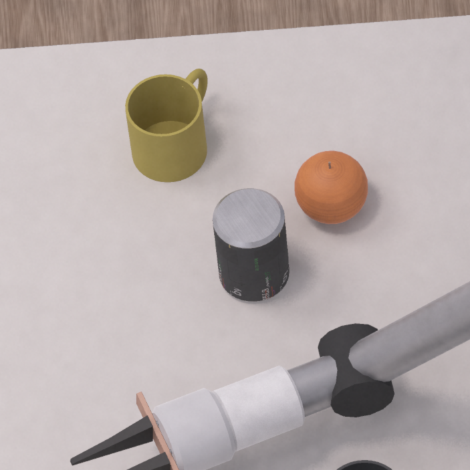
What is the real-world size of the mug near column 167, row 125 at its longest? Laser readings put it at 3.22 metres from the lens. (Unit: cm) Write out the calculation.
Distance from the camera = 322.0 cm, as given
Edges: (163, 75), (179, 180)
Span in the image = √((179 − 163)² + (180 − 75)²) = 106 px
Focal length ≈ 3710 px
True span = distance from the camera × span in the image / focal length = 322.0 × 106 / 3710 = 9.2 cm
